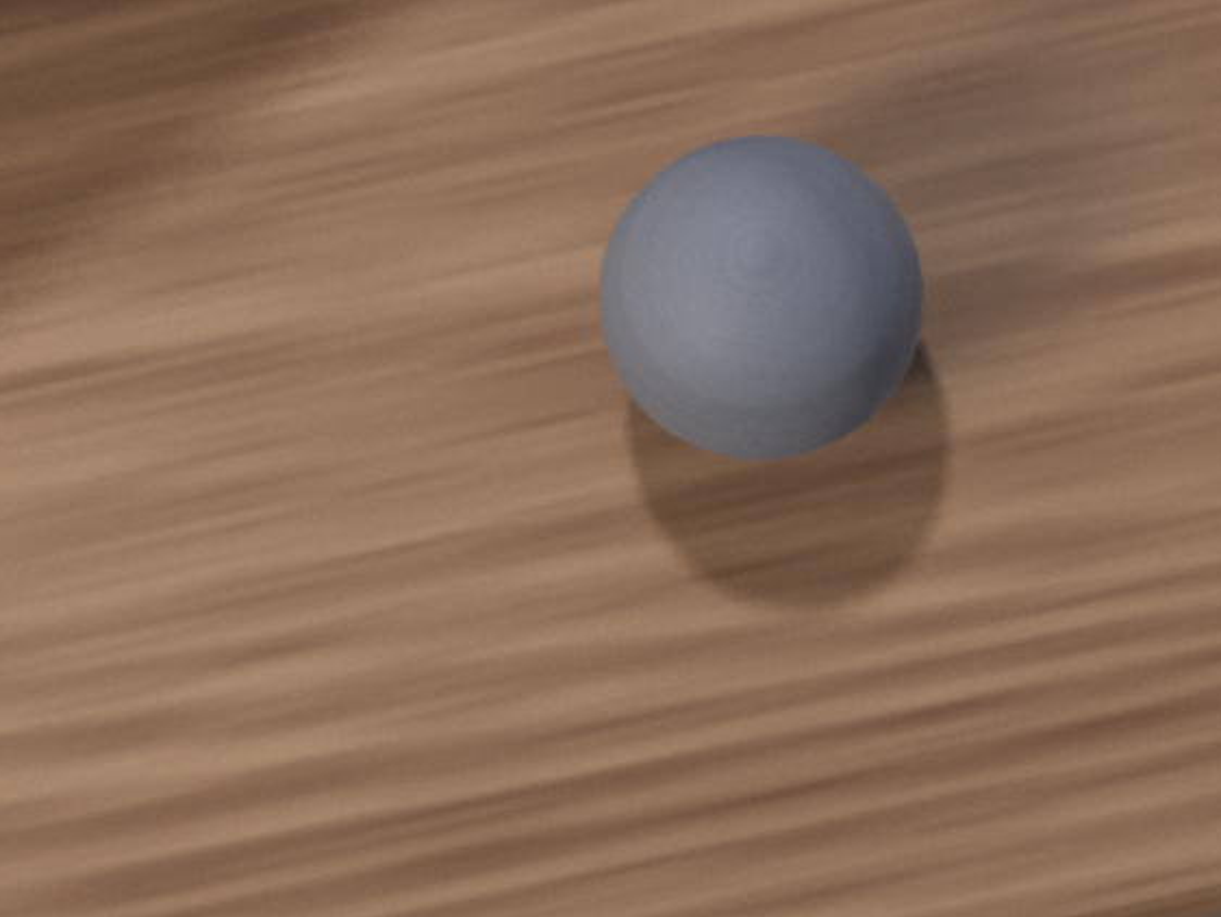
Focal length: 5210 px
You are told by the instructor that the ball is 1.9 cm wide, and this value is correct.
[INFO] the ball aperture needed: 1.9 cm
